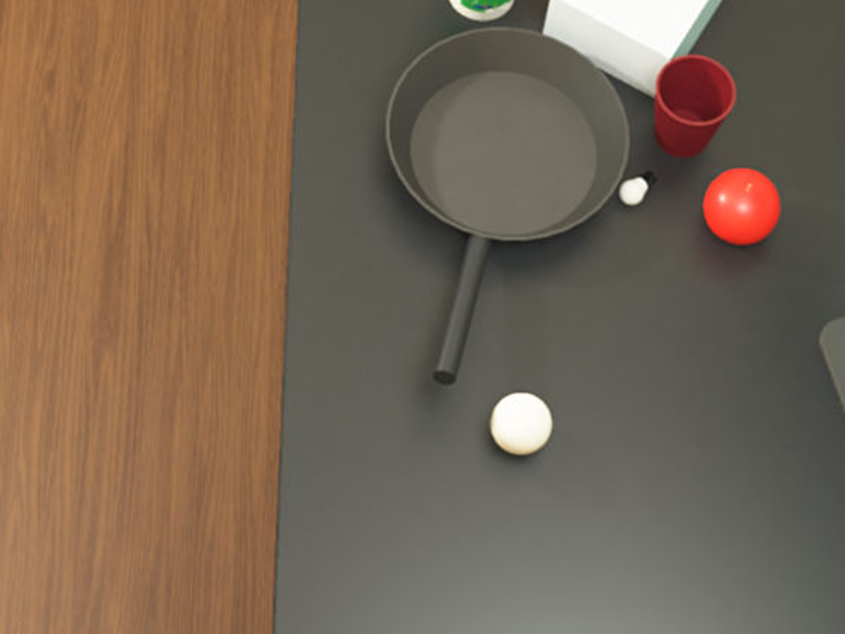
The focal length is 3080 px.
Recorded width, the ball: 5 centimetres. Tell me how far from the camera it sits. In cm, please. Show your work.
True size: about 5.0 cm (your figure)
Endpoints: (500, 444), (542, 403)
Apparent size = sqrt((542 - 500)^2 + (444 - 403)^2) = 59 px
Distance = focal length * true size / apparent size = 3080 * 5.0 / 59 = 261.0 cm
